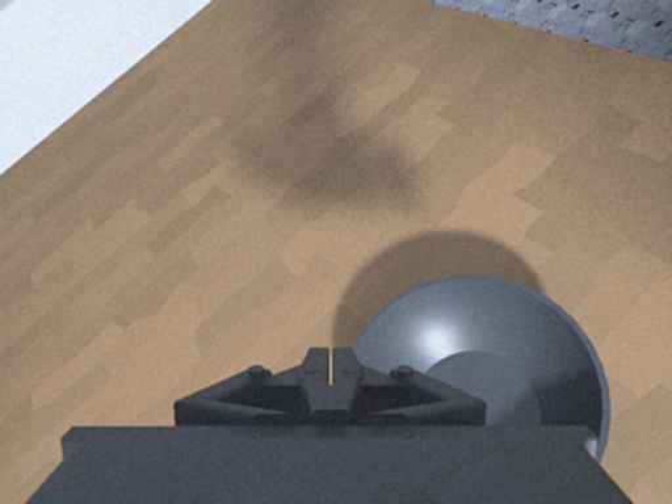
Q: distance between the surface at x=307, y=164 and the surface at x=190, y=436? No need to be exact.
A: about 35 centimetres
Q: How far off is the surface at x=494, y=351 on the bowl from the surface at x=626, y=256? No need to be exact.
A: about 9 centimetres
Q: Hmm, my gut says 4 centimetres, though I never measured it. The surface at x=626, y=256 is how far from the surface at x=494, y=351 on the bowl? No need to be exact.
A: about 9 centimetres
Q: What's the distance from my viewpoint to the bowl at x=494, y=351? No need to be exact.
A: about 27 centimetres
